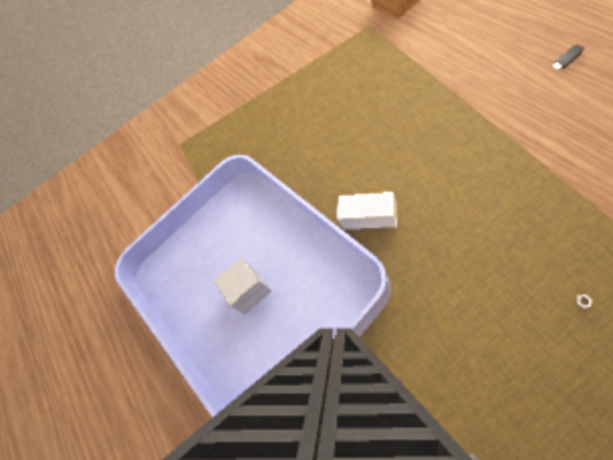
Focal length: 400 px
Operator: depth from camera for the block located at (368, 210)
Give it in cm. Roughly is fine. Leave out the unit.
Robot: 37
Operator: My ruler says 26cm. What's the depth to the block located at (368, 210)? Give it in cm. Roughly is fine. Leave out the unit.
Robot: 26
